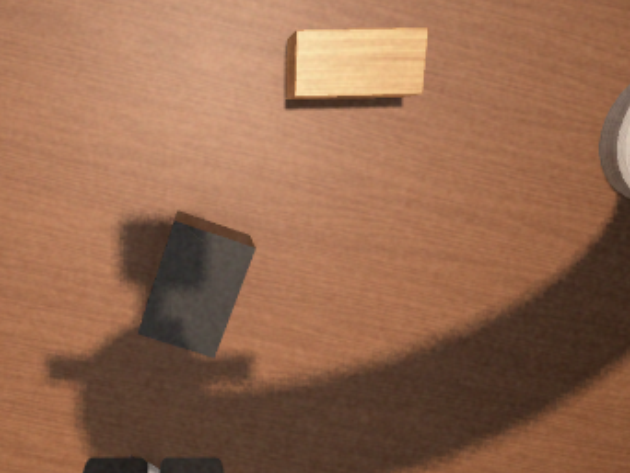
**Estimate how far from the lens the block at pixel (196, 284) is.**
Roughly 34.6 cm

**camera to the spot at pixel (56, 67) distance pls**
Roughly 34.8 cm

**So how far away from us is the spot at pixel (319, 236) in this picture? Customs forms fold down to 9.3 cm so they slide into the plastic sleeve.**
Roughly 40.4 cm

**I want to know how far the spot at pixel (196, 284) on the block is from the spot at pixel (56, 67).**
Roughly 16.5 cm

